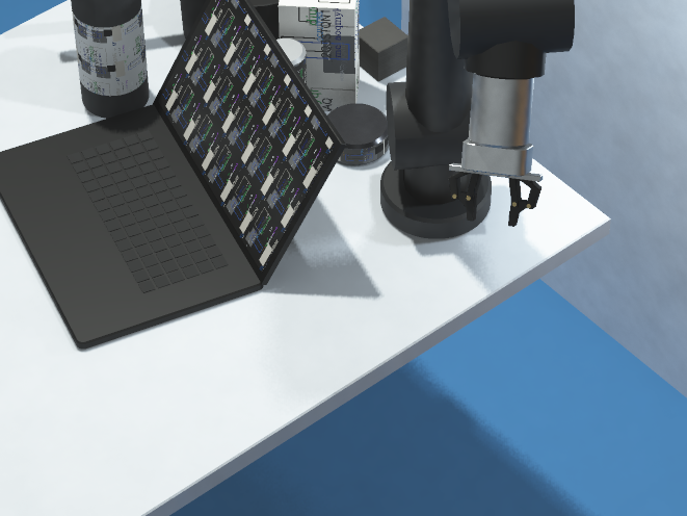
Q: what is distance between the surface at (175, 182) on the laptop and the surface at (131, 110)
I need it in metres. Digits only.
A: 0.15
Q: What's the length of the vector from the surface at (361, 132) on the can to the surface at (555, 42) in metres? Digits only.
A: 0.7
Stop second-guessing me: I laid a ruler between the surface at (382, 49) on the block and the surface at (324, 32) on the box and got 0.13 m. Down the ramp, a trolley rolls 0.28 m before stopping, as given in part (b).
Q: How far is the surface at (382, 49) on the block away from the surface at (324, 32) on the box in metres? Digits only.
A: 0.13
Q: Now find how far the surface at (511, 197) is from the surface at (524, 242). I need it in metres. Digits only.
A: 0.55
